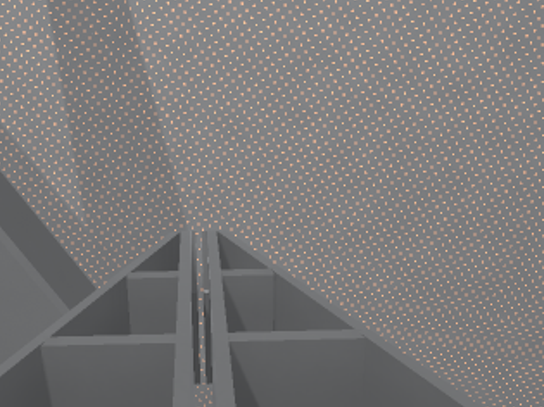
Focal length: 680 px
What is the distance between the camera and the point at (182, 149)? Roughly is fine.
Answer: 111 cm
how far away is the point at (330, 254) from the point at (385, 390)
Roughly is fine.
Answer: 113 cm
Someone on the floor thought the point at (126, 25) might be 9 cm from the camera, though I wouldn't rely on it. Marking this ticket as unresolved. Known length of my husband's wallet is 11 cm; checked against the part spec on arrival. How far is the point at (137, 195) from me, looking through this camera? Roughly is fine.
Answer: 113 cm
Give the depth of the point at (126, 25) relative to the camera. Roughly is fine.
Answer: 102 cm
